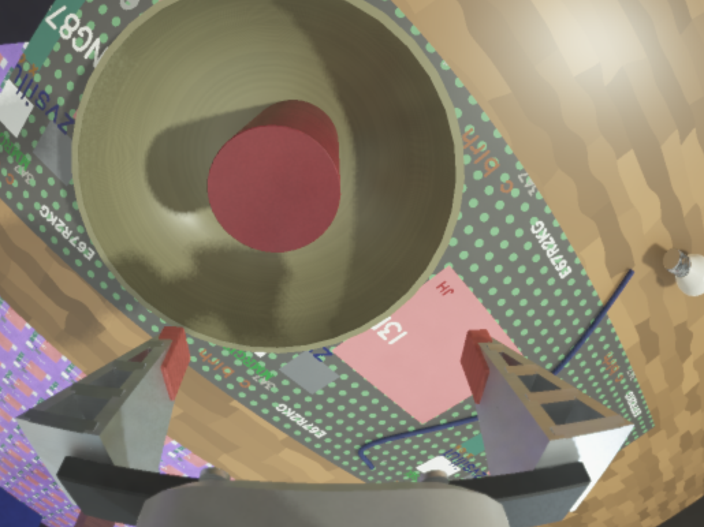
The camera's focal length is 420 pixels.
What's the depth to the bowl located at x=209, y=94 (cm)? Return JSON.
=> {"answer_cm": 16}
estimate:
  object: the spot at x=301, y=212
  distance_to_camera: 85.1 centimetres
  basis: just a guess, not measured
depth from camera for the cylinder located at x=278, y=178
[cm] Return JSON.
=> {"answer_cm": 11.5}
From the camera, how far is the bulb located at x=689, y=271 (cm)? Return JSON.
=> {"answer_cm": 19.4}
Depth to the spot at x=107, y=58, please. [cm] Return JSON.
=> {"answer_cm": 11.2}
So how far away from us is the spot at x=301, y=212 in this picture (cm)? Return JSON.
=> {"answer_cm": 12}
